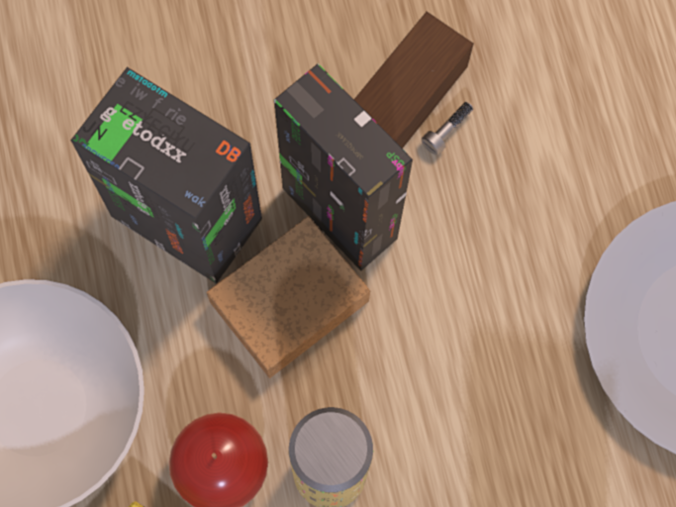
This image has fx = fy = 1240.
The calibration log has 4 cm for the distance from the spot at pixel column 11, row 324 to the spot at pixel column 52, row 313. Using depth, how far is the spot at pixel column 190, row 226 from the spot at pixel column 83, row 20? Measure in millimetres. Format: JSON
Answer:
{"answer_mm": 345}
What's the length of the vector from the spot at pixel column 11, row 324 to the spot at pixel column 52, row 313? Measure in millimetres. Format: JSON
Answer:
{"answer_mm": 40}
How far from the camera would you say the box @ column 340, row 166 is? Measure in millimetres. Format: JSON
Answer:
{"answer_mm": 978}
